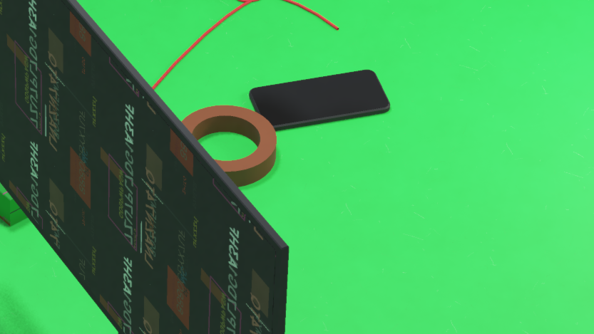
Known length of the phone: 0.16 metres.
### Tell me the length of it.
0.16 metres

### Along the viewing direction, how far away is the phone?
4.42 metres

